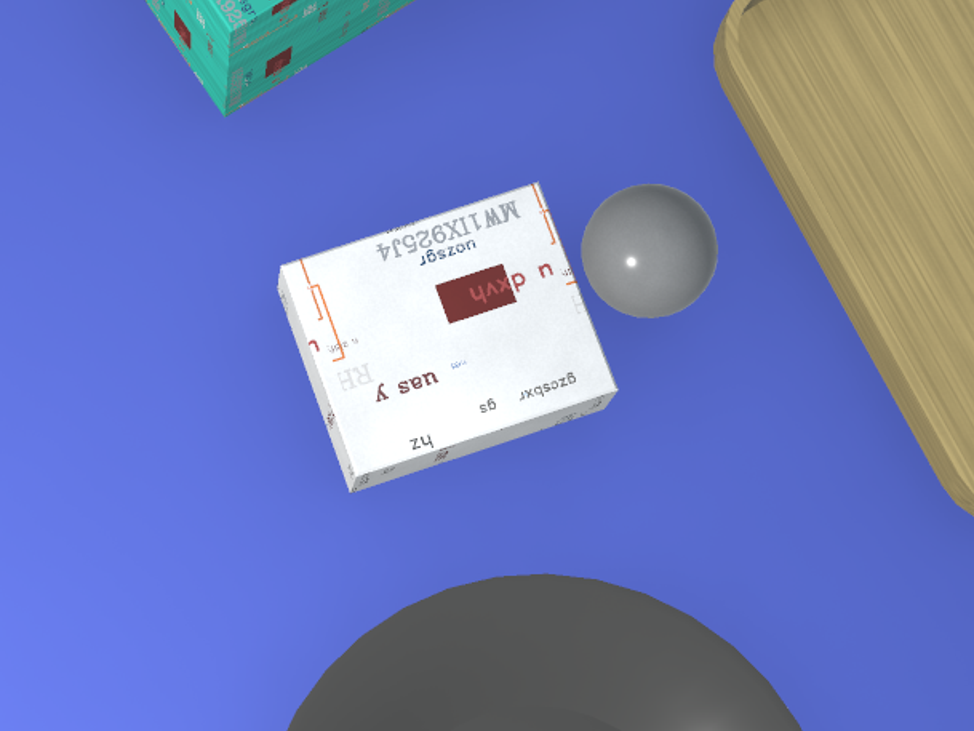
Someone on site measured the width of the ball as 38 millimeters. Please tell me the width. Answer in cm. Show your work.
Actual span ≈ 3.8 cm (as stated)
So the width is 3.8 cm.
